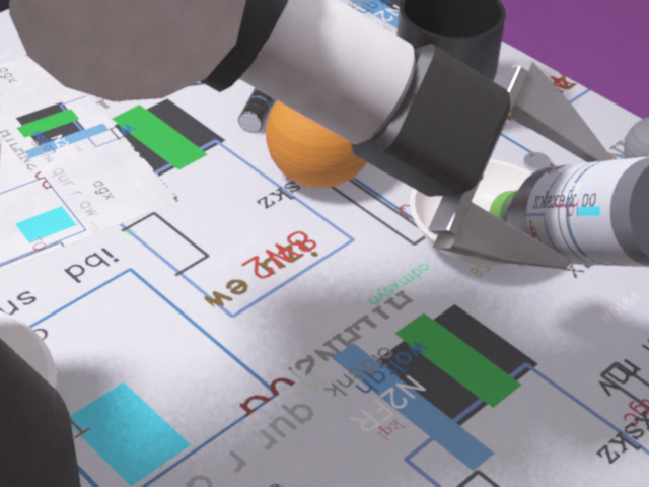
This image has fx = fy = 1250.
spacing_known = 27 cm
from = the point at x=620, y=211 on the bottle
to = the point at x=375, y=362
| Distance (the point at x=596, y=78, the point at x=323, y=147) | 215.3 cm |
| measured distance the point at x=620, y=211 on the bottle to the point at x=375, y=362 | 27 cm |
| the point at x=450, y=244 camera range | 78.7 cm |
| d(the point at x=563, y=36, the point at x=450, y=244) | 251.9 cm |
